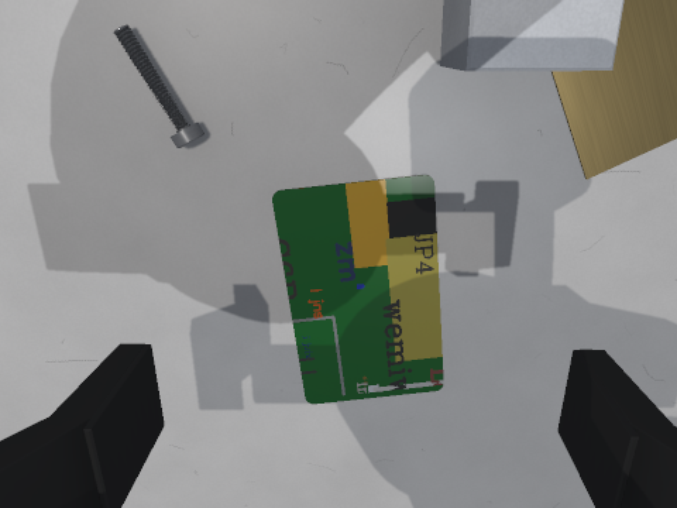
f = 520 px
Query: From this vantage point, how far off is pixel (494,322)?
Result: 191mm.
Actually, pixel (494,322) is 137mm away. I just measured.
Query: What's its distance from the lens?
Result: 137mm.
